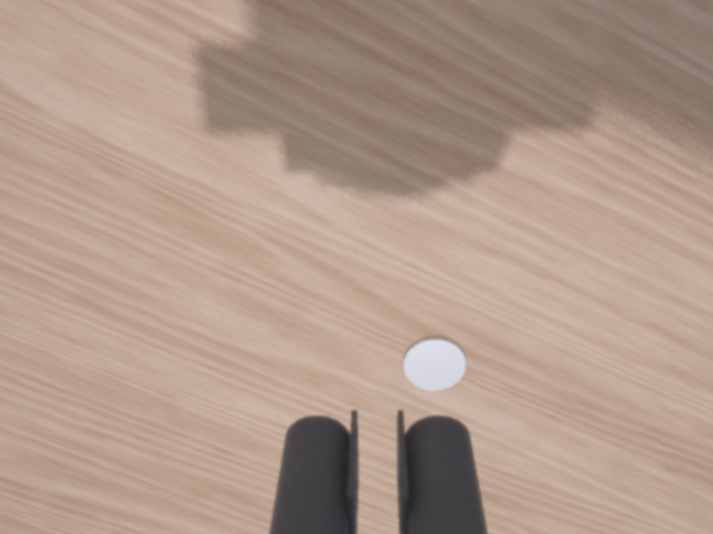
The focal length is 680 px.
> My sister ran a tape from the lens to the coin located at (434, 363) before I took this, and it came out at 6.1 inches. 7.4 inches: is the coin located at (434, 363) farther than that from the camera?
no
